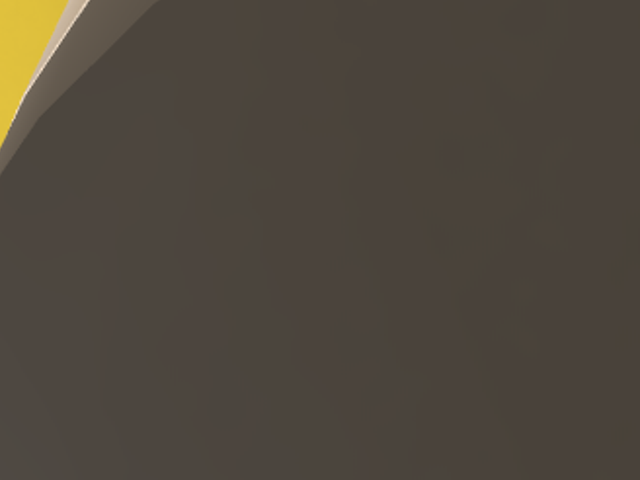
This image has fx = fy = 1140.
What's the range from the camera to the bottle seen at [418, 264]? Approx. 1.2 inches
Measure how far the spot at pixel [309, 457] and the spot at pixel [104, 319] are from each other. Approx. 0.4 inches
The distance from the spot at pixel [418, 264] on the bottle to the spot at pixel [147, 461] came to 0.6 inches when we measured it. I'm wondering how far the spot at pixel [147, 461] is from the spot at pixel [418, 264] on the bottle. 0.6 inches
